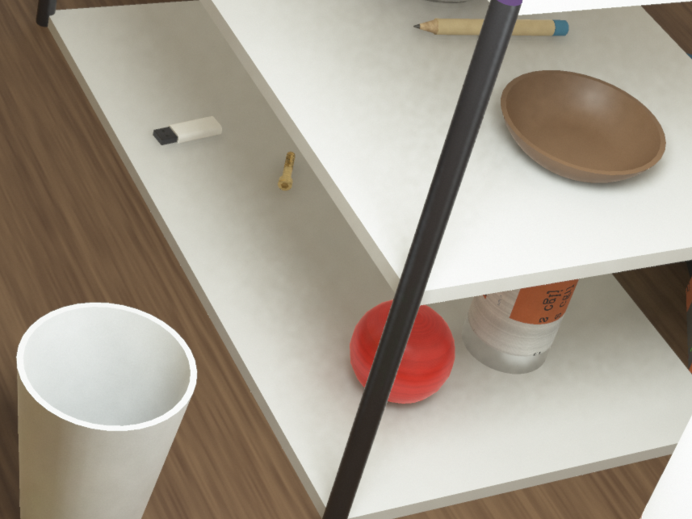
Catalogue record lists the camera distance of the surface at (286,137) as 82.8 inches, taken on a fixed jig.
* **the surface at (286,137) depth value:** 82.8 inches
